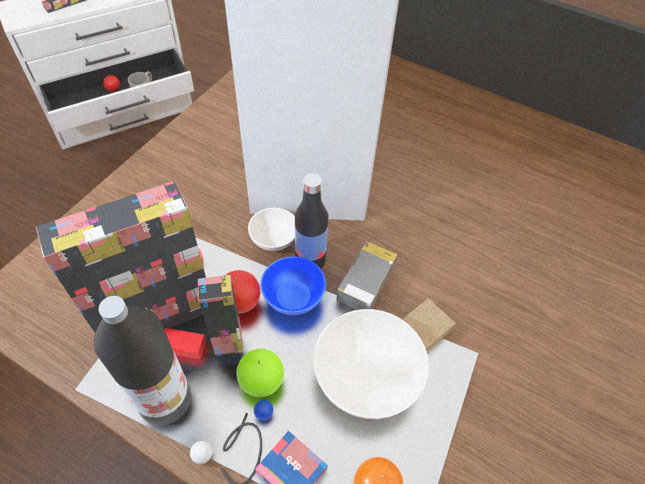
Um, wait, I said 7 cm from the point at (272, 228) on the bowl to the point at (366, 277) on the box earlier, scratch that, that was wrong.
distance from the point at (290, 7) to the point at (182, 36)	228 cm.
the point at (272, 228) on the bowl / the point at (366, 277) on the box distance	23 cm.
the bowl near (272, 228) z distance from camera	112 cm.
